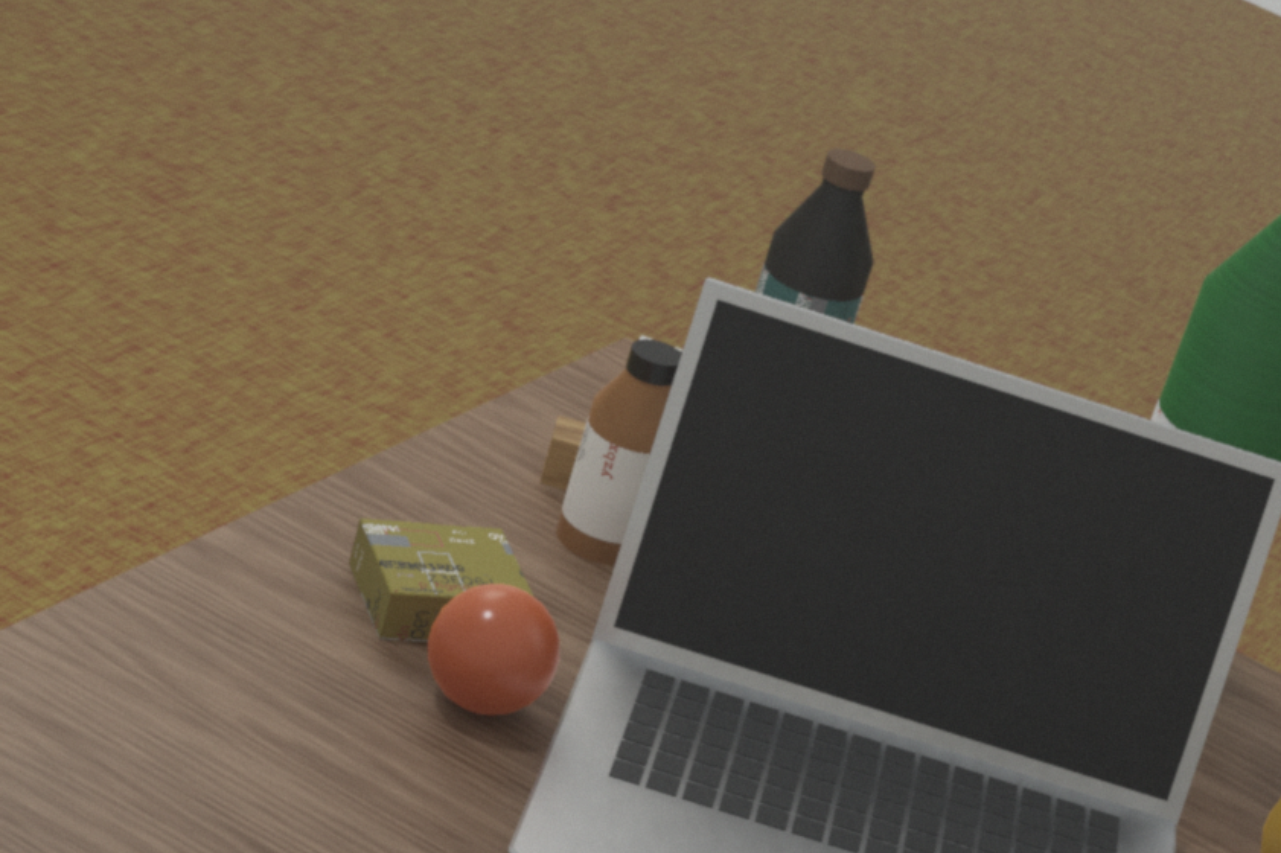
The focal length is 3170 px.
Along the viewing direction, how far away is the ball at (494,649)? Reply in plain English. The ball at (494,649) sits about 1.57 metres away.
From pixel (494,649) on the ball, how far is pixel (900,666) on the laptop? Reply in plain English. ~0.23 metres
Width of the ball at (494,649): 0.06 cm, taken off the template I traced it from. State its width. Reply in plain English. I think there's been a mix-up: it looks like 0.06 metres, not 0.06 cm.
